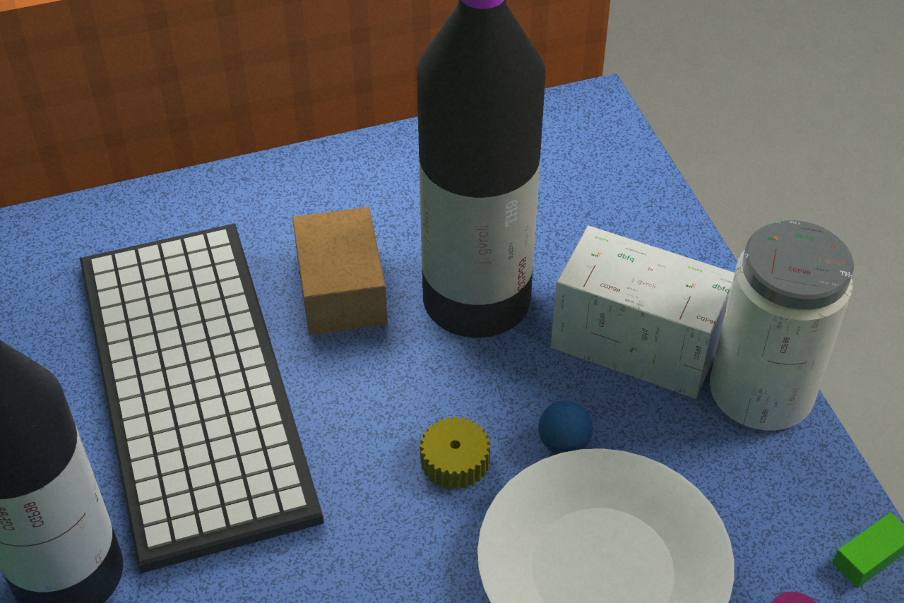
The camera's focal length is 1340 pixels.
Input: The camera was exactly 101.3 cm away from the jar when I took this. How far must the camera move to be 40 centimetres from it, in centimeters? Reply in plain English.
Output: It works out to 61.3 centimetres.
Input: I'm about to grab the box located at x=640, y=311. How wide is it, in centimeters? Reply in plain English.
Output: 14.2 centimetres
